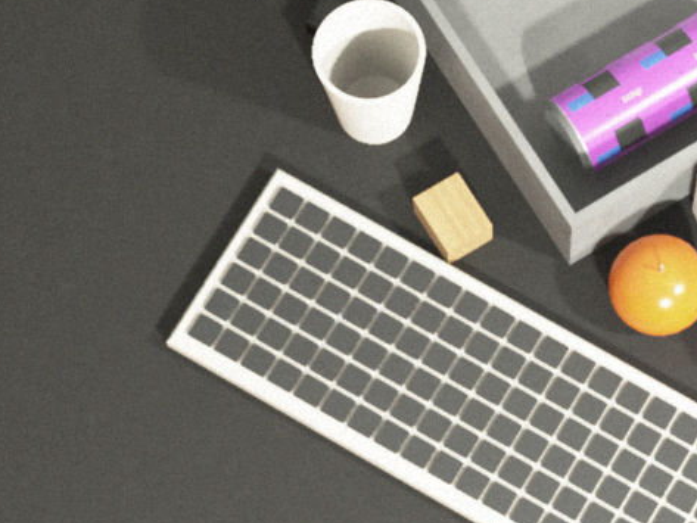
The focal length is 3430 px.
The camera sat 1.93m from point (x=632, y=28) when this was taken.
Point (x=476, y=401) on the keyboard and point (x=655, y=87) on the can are 0.2m apart.
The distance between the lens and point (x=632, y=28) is 1.93m.
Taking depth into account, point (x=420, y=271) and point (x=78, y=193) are 0.2m apart.
